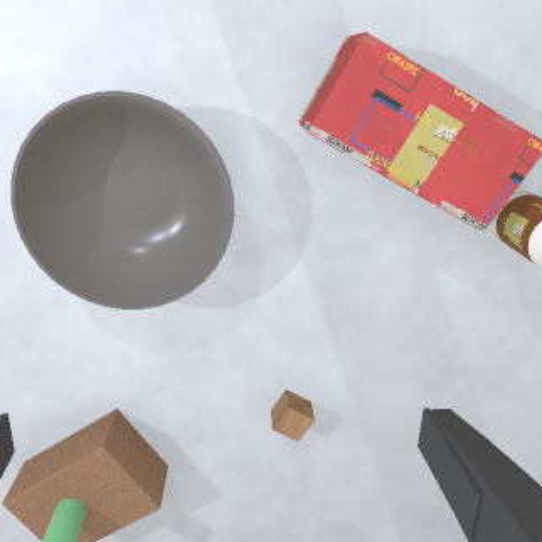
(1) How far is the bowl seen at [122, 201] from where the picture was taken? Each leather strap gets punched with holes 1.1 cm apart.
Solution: Close to 43 cm.
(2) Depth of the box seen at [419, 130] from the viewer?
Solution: 36 cm or so.
